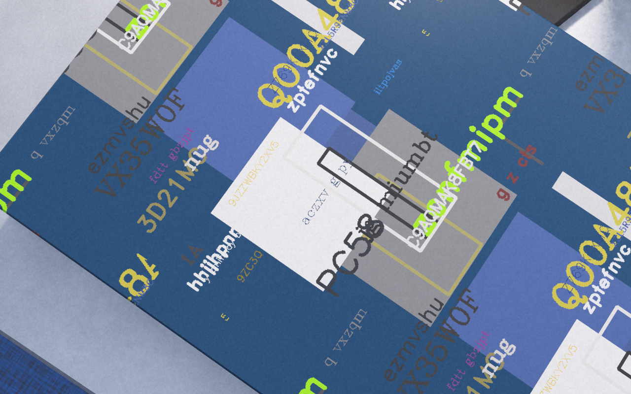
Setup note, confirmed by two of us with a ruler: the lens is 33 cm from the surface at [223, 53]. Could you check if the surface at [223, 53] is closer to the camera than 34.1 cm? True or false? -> True.
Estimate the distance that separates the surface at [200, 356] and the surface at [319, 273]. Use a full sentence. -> In the real scene, the surface at [200, 356] and the surface at [319, 273] are separated by 7.9 cm, point to point.
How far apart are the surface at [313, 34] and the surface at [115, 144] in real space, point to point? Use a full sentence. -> A string stretched from the surface at [313, 34] to the surface at [115, 144] would measure 9.2 cm.
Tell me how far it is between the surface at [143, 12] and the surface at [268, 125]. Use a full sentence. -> Taking depth into account, the surface at [143, 12] and the surface at [268, 125] are 7 cm apart.
